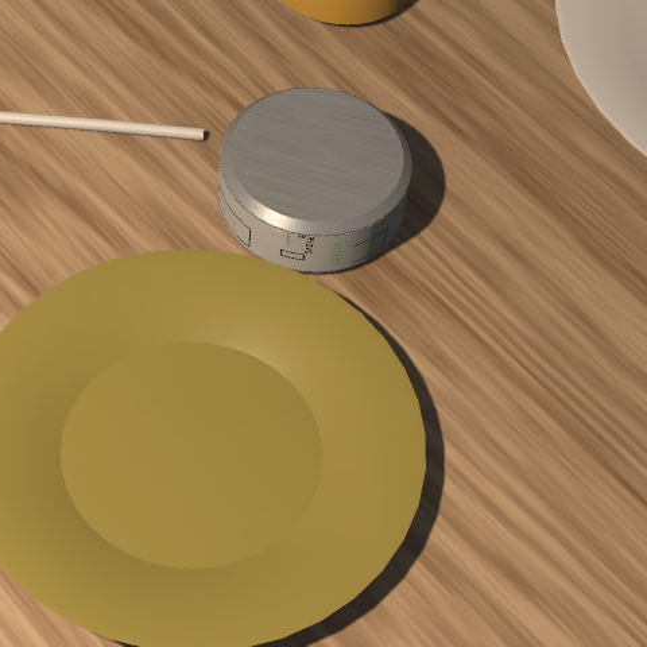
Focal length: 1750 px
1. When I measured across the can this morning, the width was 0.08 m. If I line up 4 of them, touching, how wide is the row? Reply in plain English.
Going by the figure you gave, it's 0.32 m.
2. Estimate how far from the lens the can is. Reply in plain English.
It's 0.74 m away.
